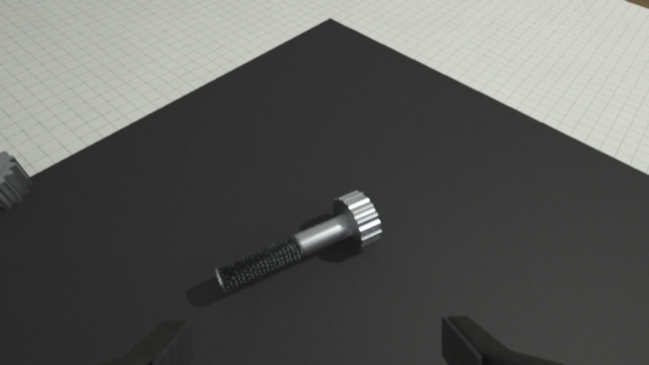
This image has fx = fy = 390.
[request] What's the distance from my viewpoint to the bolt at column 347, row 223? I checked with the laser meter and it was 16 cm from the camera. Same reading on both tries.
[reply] 16 cm
